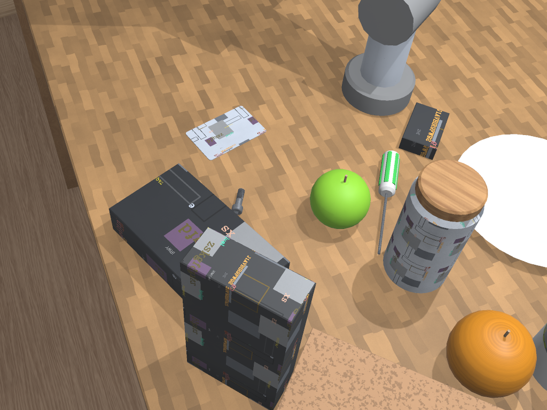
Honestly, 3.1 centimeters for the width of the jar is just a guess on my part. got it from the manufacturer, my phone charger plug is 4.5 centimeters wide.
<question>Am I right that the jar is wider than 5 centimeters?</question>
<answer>Yes.</answer>
